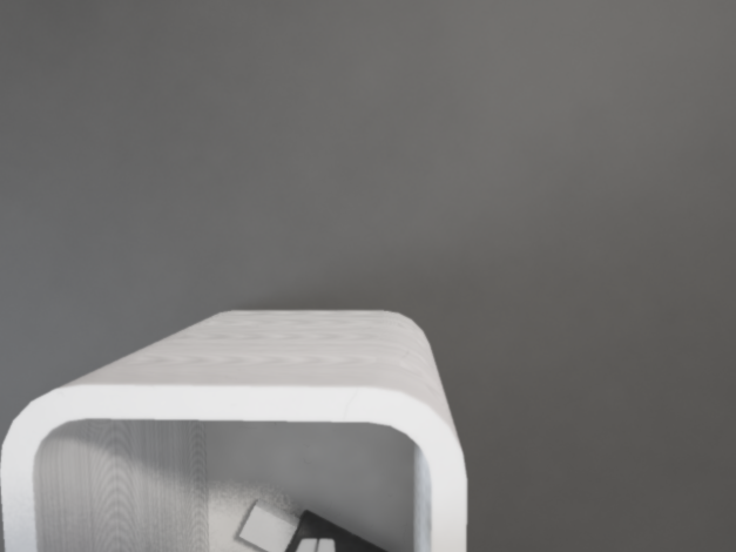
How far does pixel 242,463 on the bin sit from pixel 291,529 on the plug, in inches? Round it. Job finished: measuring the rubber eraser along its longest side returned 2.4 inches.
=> 1
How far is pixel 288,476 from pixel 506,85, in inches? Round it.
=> 6
